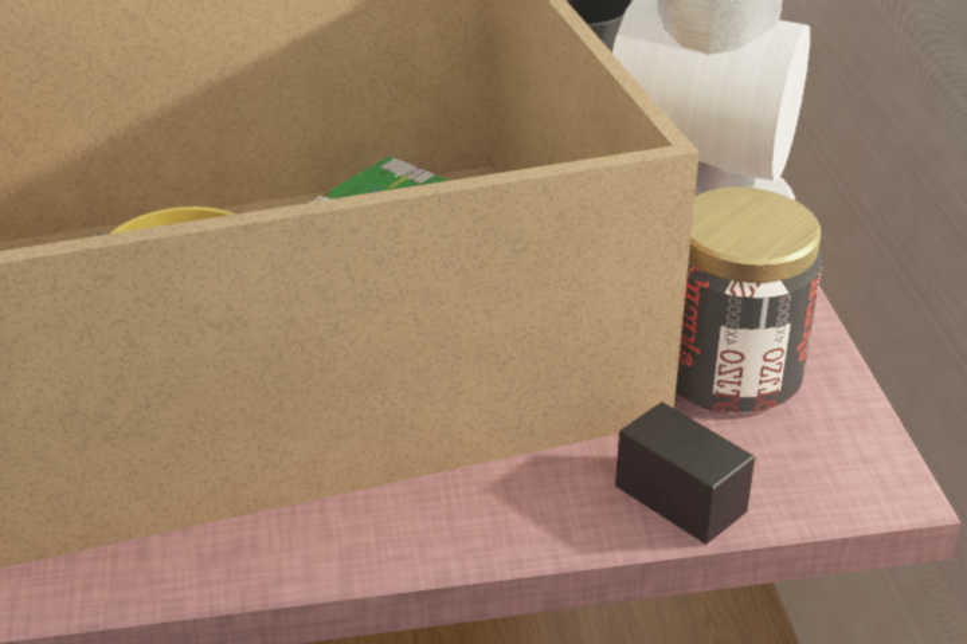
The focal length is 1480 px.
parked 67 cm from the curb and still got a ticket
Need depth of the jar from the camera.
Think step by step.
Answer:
Real span ~ 12.4 cm
Opposite edges: (739, 414), (762, 190)
Span in the image = sqrt((762 - 739)**2 + (414 - 190)**2) = 225 px
Depth = focal length * real span / span in the image = 1480 * 12.4 / 225 = 81.6 cm
